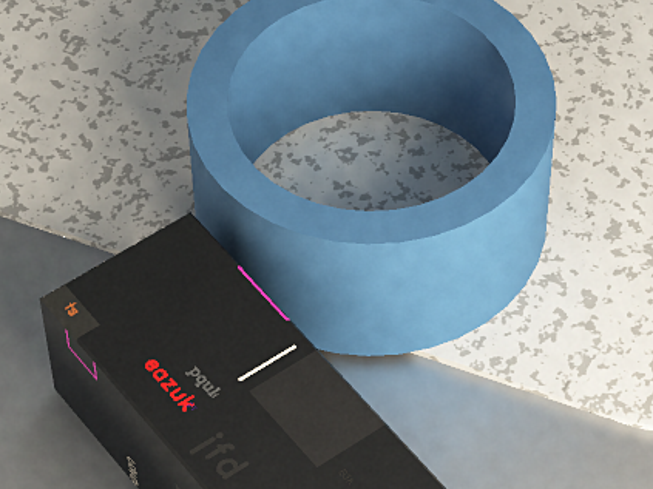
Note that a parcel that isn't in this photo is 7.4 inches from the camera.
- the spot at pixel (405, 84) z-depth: 29.6 inches
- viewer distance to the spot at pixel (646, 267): 28.6 inches
